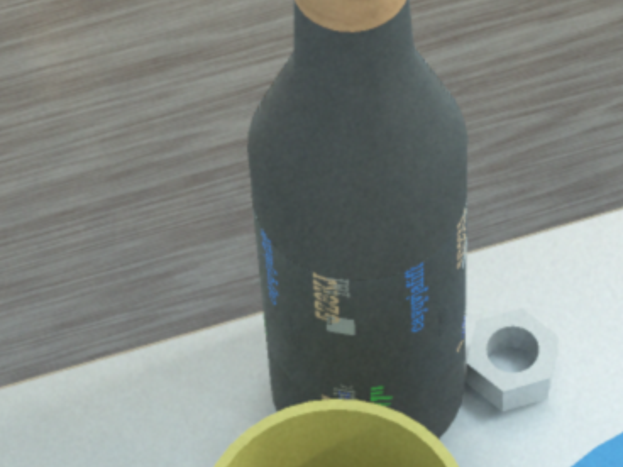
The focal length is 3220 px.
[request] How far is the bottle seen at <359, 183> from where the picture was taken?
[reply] 846 millimeters
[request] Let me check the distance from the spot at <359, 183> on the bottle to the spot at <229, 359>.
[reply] 165 millimeters
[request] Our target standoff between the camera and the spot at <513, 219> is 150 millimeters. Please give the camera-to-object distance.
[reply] 1476 millimeters
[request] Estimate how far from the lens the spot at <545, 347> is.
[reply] 980 millimeters
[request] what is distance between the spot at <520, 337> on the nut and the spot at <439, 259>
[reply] 110 millimeters
